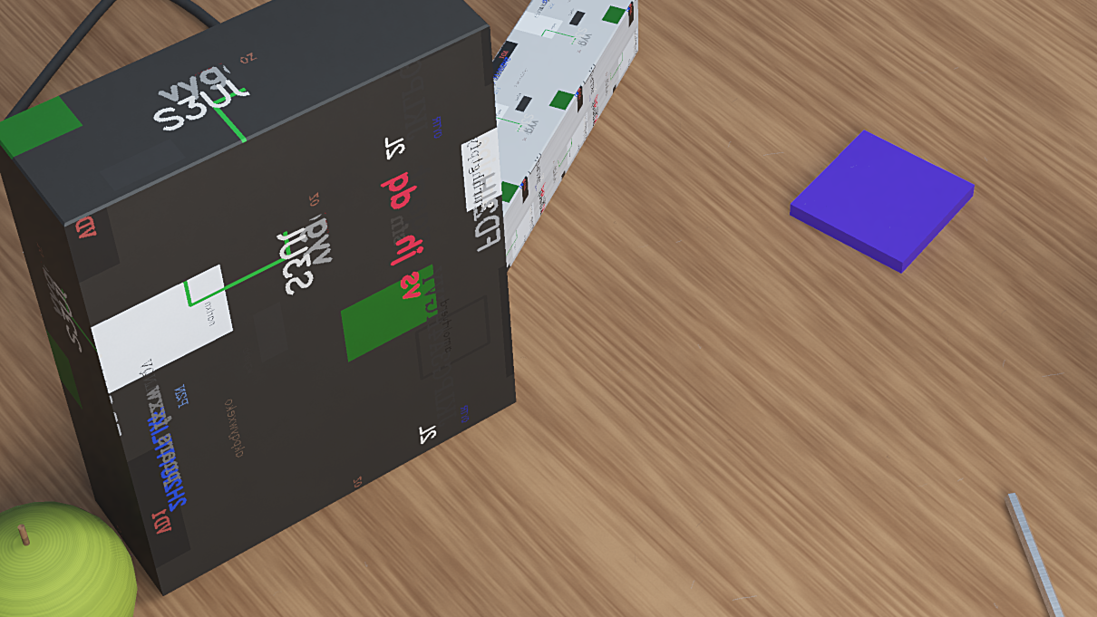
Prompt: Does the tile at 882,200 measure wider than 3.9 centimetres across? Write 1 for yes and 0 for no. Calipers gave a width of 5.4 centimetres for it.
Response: 1

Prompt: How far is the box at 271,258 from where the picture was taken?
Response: The camera is 74 centimetres from the box at 271,258.

